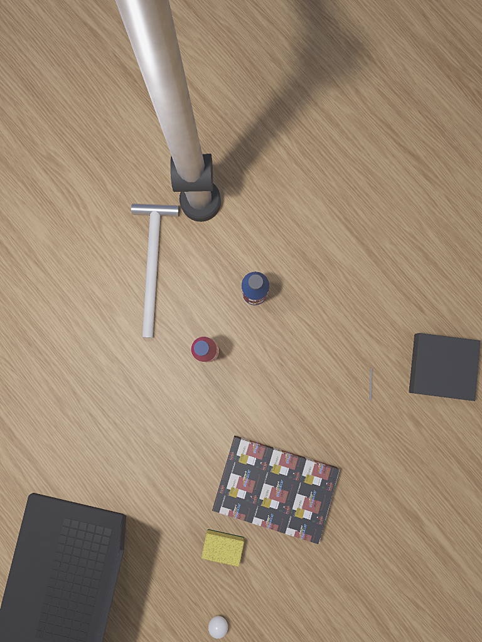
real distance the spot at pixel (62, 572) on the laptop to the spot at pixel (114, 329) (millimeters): 555
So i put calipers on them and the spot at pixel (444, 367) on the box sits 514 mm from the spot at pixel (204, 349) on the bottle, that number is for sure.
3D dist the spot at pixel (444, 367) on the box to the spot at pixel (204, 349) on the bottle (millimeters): 514
